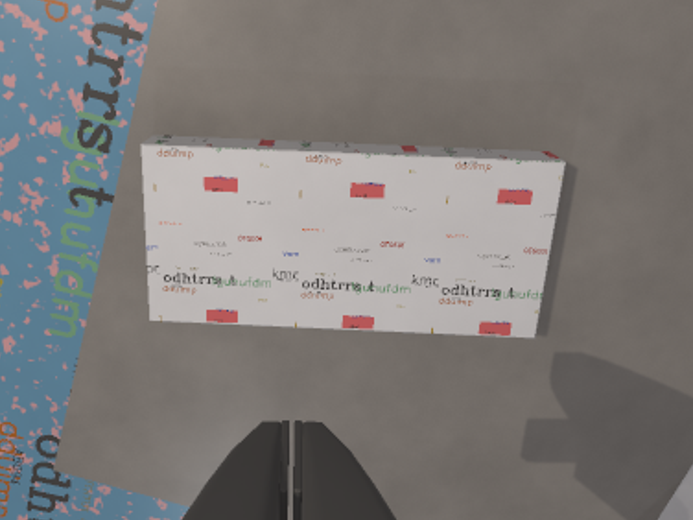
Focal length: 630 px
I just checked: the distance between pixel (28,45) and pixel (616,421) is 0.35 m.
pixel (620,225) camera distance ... 0.31 m
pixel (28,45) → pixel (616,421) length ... 0.35 m
